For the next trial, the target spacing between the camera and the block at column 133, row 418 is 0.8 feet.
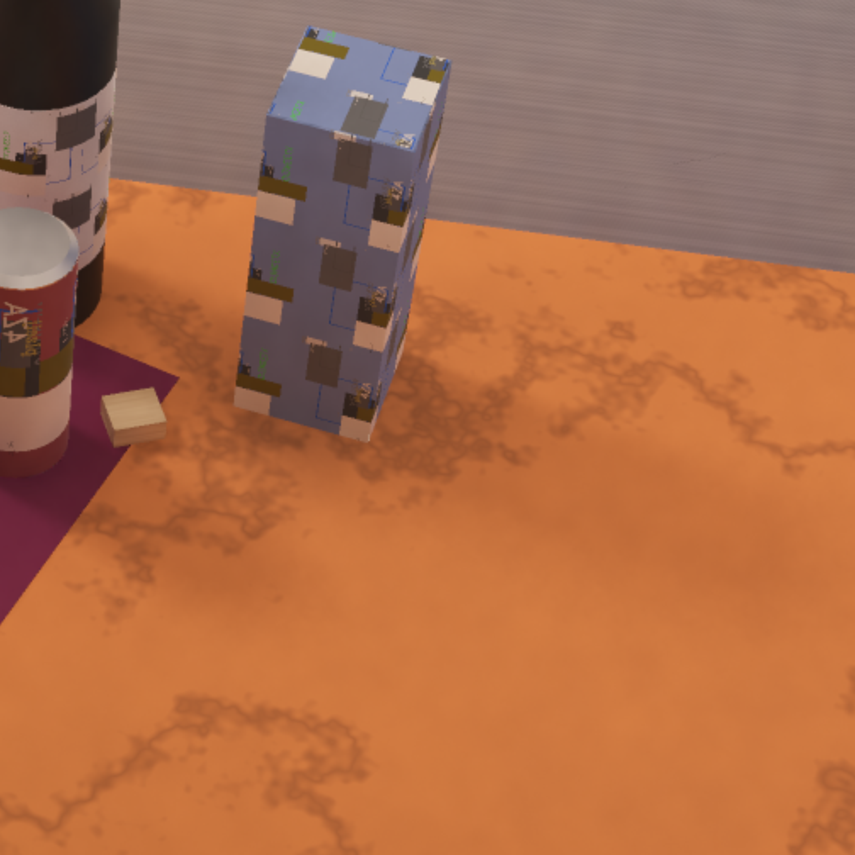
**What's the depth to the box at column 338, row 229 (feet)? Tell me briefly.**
Approximately 4.4 feet.

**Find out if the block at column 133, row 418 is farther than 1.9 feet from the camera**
Yes

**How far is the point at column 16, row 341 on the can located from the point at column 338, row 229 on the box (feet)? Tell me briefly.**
Roughly 0.5 feet in a straight line.

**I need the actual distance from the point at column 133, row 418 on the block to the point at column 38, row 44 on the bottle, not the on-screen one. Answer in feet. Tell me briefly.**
0.6 feet or so.

